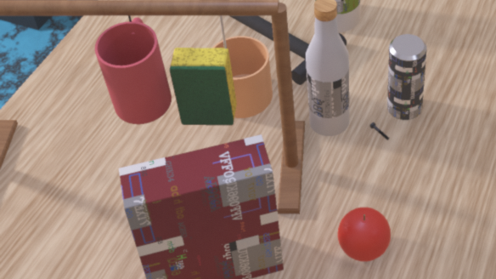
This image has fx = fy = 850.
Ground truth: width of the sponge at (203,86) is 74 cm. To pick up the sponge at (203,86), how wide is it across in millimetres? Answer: 74 cm can't be right. It looks like about 74 mm.
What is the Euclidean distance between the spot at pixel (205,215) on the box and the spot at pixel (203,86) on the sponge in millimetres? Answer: 163 mm
